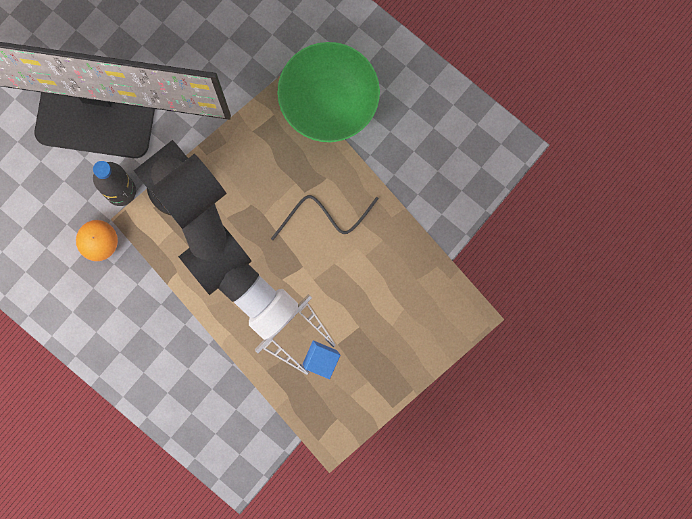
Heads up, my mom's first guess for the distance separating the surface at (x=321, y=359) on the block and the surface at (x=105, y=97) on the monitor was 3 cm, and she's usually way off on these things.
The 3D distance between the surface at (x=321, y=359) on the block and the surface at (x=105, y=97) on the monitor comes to 66 cm.
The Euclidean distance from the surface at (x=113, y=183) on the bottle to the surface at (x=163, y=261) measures 22 cm.
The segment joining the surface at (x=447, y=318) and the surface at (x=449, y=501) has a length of 71 cm.
